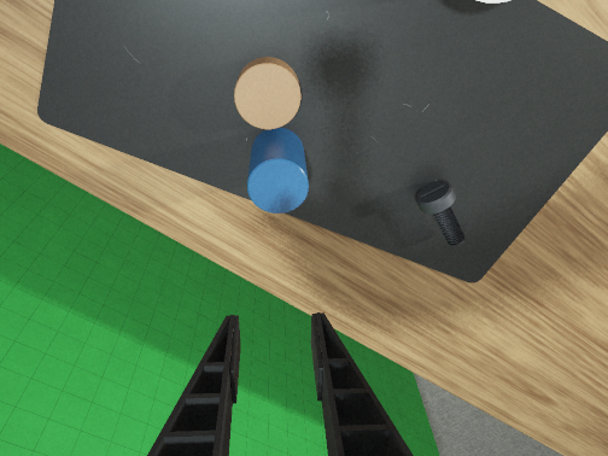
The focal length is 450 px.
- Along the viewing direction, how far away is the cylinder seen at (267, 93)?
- 15.6 in
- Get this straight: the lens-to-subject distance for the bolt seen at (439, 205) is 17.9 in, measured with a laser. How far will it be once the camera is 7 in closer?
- 10.9 in
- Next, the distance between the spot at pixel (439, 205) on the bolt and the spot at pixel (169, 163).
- 10.9 in
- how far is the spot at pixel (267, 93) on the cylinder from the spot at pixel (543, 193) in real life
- 12.6 in
